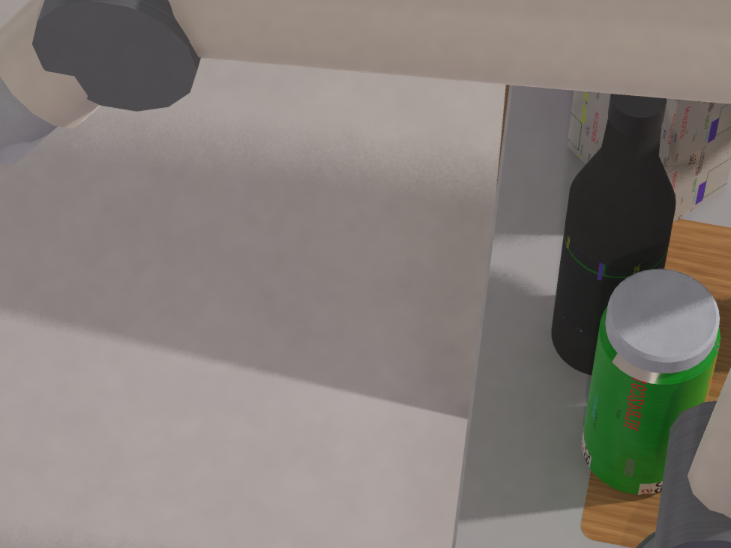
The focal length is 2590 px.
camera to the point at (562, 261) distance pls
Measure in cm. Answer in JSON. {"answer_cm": 149.1}
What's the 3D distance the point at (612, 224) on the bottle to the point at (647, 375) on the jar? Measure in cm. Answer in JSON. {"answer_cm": 8.9}
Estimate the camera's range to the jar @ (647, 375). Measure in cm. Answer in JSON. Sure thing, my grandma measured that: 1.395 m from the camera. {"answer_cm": 139.5}
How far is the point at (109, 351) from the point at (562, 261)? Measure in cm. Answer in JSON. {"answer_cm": 117.8}
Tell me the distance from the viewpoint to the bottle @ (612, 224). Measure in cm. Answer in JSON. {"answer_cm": 142.6}
